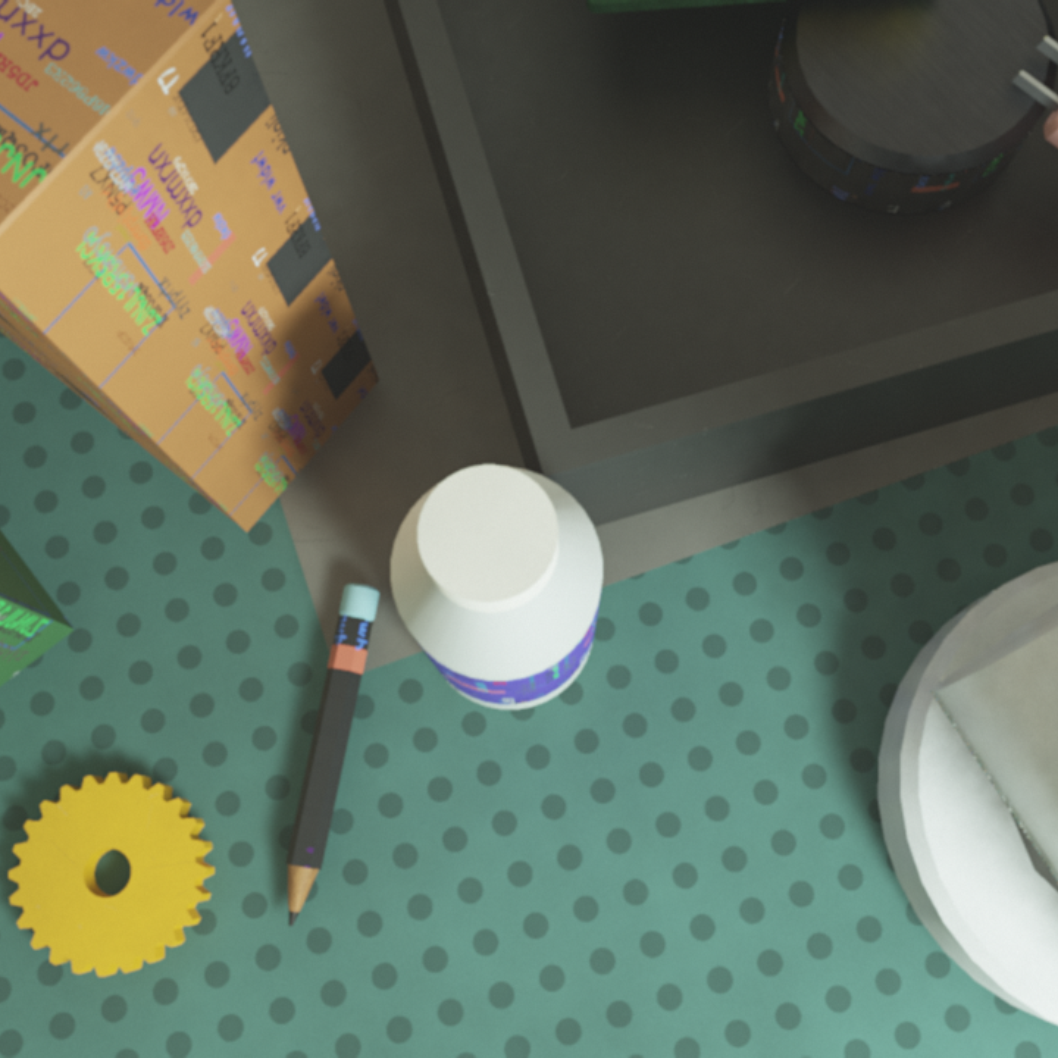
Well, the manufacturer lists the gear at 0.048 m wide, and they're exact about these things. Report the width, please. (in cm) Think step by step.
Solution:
Physical size ≈ 4.8 cm (as stated)
Answer: 4.8 cm
